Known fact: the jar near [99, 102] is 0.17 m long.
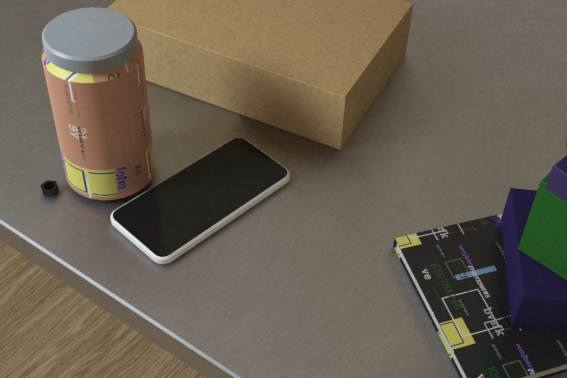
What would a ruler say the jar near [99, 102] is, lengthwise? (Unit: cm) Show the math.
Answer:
Real size = 17.0 cm (from the question)
There's nothing to calculate: the length is 17.0 cm.
